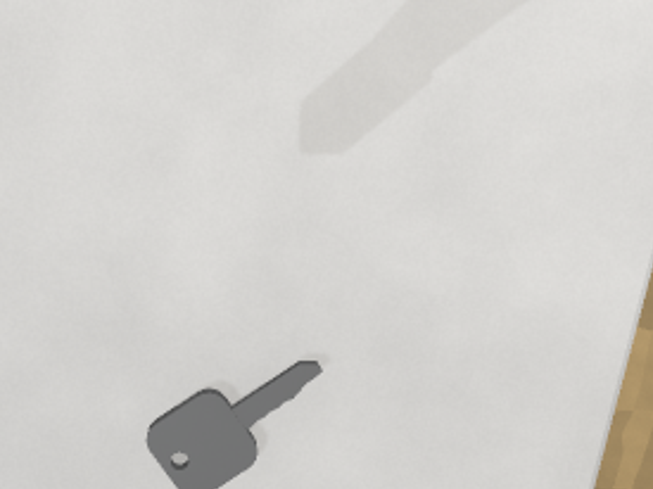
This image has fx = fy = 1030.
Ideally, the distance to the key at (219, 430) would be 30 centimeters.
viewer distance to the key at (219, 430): 22.1 centimeters
